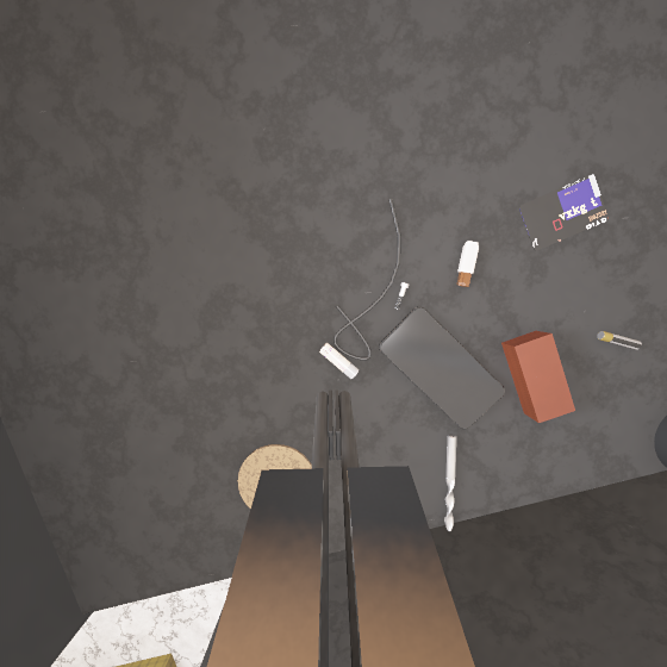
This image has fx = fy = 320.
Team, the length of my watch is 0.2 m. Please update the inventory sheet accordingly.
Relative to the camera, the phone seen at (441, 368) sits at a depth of 0.375 m.
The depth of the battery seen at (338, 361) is 0.371 m.
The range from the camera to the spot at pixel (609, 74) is 0.343 m.
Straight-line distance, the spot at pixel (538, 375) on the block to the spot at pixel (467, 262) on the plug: 0.146 m.
